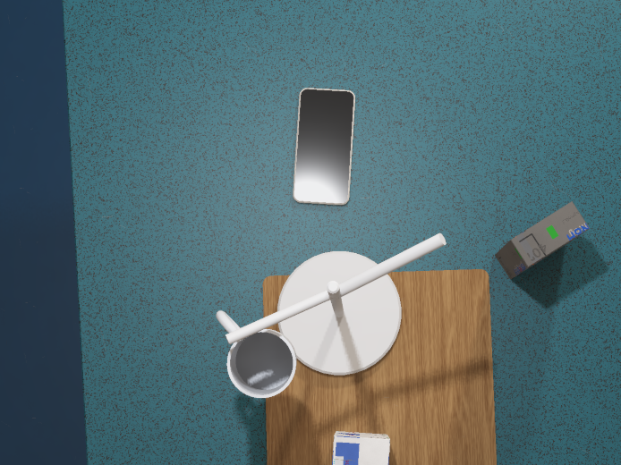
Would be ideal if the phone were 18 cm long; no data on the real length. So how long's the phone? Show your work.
Distance from the camera ~ 163.6 cm
Edges: (320, 203), (327, 90)
Apparent size = sqrt((327 - 320)**2 + (203 - 90)**2) = 113 px
Focal length ~ 1250 px
Physical size = distance from the camera * apparent size / focal length = 163.6 * 113 / 1250 = 14.8 cm
